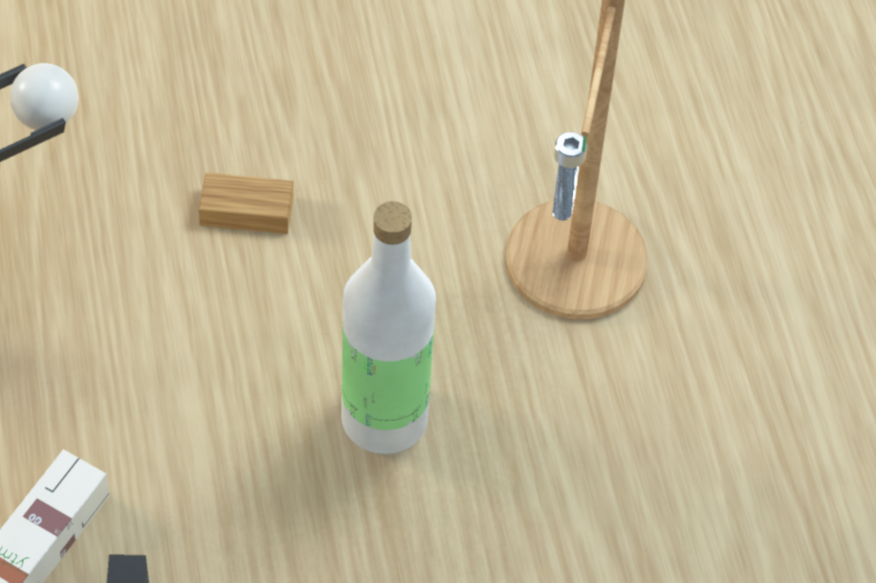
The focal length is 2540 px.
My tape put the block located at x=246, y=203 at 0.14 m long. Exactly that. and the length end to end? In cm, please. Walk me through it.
True size = 14.0 cm, as given
Answer: 14.0 cm
